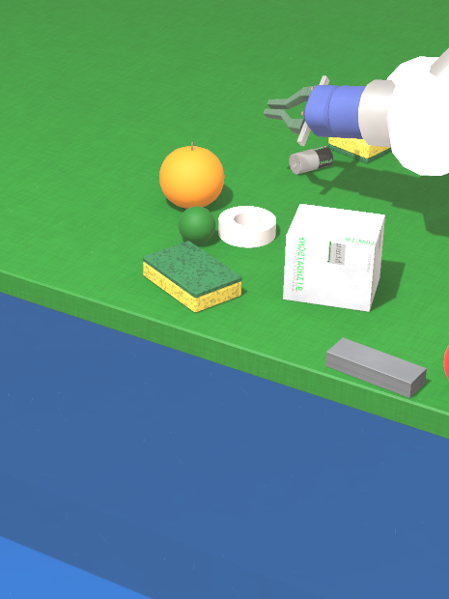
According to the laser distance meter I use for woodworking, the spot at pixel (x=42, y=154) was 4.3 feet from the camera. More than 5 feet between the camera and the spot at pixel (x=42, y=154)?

no

